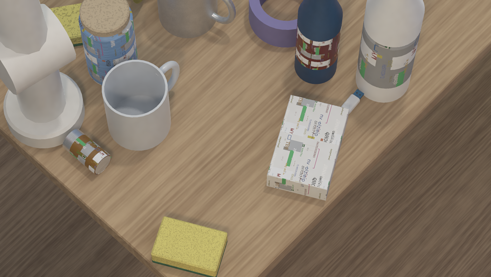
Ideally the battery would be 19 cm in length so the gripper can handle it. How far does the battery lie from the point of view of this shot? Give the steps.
Physical size ≈ 6.8 cm
Opposite edges: (67, 135), (106, 167)
Size in the image = √((106 − 67)² + (167 − 135)²) = 50 px
Focal length ≈ 1400 px
Distance = focal length × physical size ÷ size in the image = 1400 × 6.8 ÷ 50 = 190.4 cm
